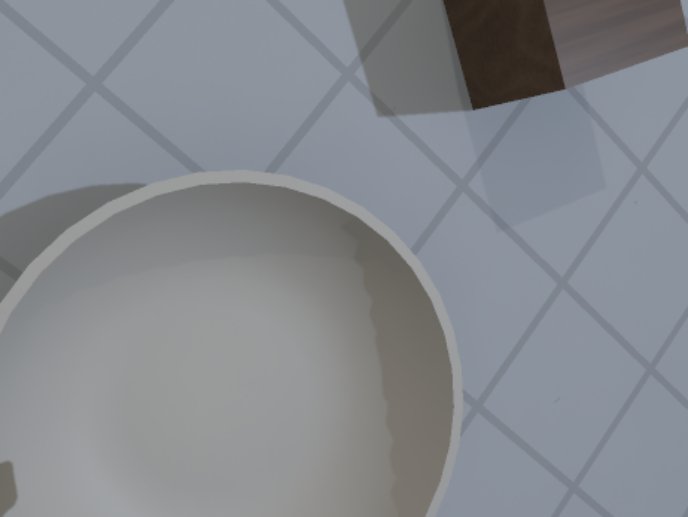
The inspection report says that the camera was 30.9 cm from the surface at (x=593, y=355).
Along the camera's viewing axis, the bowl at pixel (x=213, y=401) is 24.2 cm out.
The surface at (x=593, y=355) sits 30.9 cm from the camera.
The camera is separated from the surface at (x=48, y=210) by 22.2 cm.
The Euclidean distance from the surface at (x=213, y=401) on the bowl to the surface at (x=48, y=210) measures 8.5 cm.
